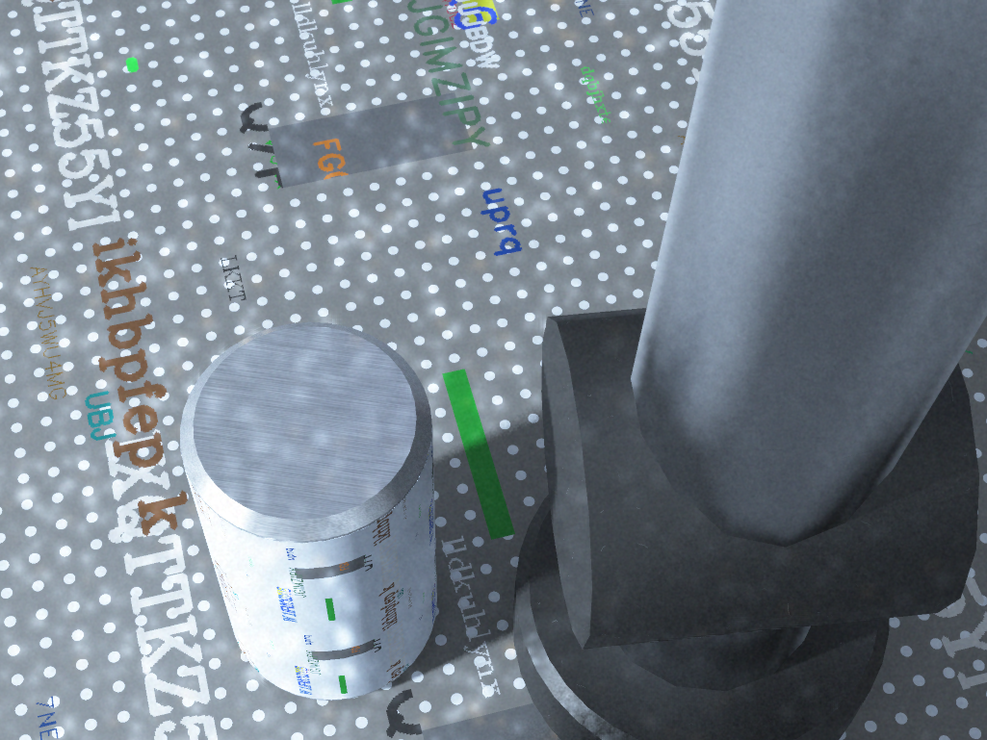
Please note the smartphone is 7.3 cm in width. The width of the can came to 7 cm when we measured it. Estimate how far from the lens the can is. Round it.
It's 46 cm away.
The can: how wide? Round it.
7 cm
